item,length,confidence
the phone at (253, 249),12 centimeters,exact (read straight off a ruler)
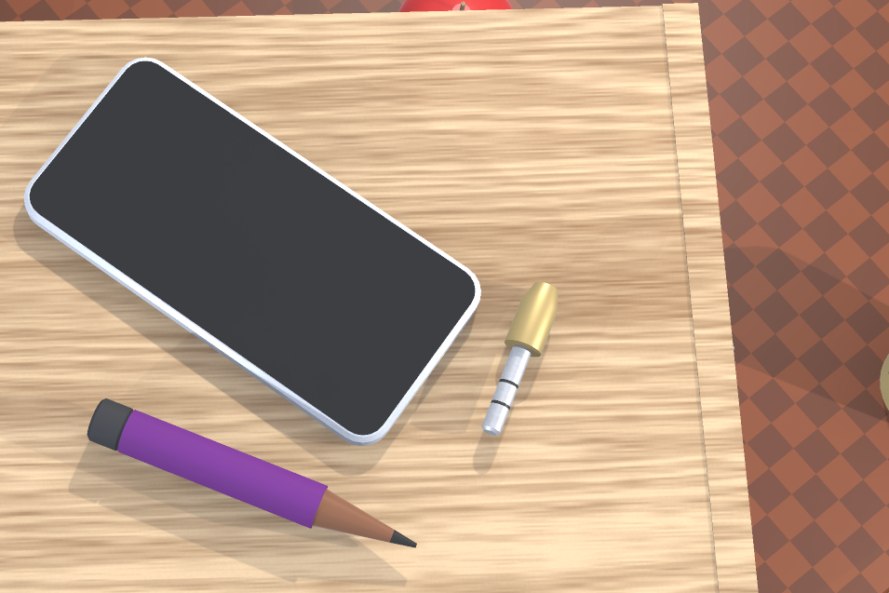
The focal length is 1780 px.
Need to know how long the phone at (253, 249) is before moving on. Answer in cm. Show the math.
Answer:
Actual size = 12.0 cm, as given
No estimate is needed, so the answer is 12.0 cm.
